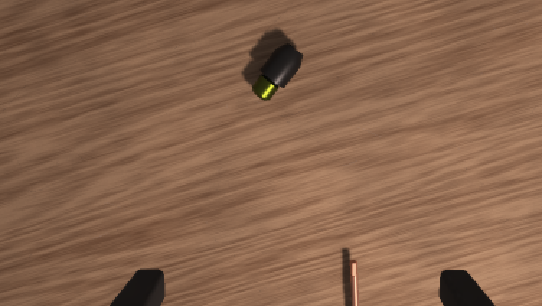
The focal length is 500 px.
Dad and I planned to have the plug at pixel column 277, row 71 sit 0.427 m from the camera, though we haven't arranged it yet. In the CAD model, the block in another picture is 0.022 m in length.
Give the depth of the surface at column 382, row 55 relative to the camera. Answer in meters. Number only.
0.32
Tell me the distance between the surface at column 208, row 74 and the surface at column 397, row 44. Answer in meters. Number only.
0.125
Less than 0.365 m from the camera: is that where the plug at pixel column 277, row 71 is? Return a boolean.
true
